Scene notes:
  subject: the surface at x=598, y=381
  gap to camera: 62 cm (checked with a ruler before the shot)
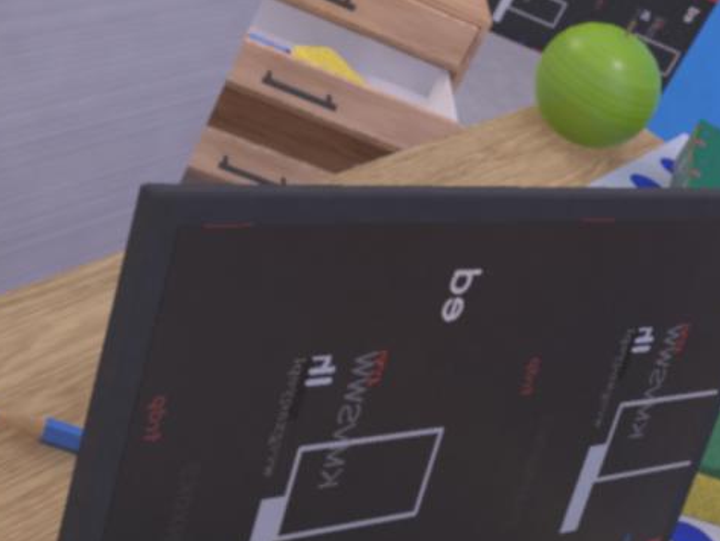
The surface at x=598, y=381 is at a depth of 62 cm.
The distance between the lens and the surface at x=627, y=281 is 61 cm.
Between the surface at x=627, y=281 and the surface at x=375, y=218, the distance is 14 cm.
